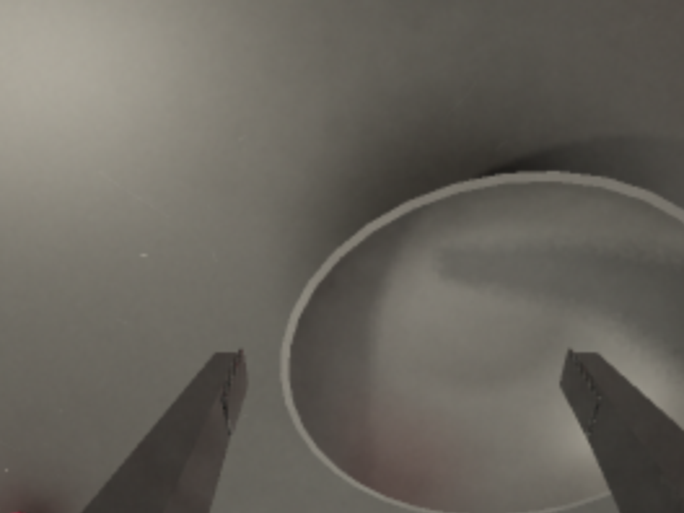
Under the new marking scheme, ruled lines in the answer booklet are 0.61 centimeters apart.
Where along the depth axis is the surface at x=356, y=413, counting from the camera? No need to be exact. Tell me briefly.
I'd estimate 21 centimeters.
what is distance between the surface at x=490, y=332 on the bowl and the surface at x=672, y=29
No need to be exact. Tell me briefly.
Close to 13 centimeters.
